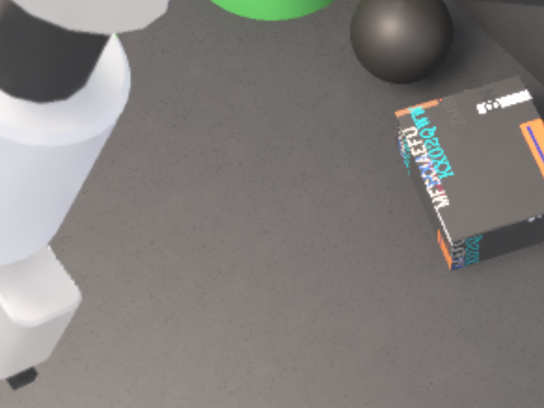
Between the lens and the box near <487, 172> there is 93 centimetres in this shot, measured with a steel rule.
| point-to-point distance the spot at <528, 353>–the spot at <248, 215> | 14 centimetres |
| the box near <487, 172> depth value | 93 centimetres |
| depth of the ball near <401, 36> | 95.1 centimetres |
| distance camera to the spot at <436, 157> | 93.6 centimetres |
